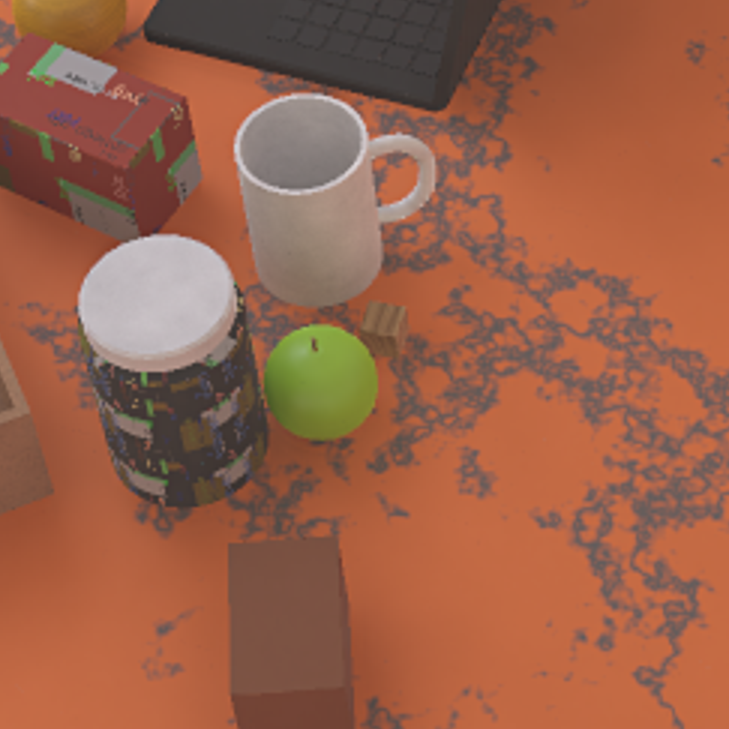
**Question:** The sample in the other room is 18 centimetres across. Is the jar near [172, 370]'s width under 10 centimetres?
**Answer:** Yes

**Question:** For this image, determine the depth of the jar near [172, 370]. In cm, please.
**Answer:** 139

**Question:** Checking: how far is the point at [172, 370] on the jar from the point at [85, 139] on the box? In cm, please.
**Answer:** 22

